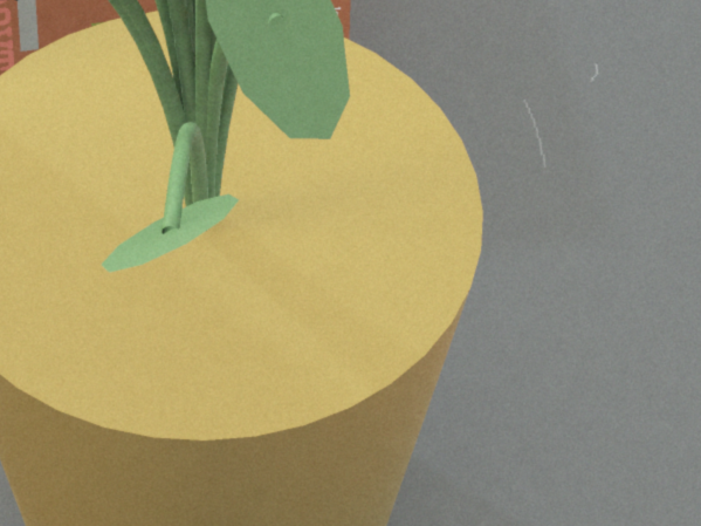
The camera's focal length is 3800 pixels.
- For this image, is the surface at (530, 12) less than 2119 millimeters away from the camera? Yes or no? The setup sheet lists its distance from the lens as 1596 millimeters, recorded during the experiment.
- yes
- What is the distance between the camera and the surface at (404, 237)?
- 1294 millimeters
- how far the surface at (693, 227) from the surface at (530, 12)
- 132 millimeters
